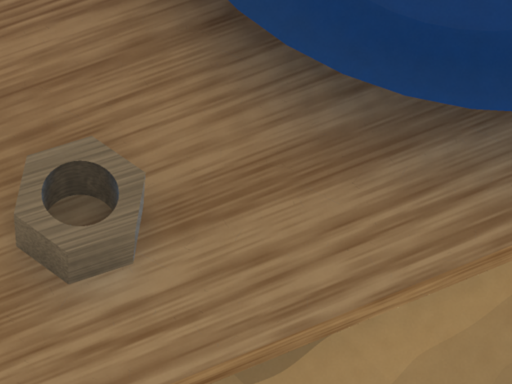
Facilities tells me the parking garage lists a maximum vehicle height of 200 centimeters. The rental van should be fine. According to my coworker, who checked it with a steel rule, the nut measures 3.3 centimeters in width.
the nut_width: 3.3 centimeters
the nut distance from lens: 40.1 centimeters
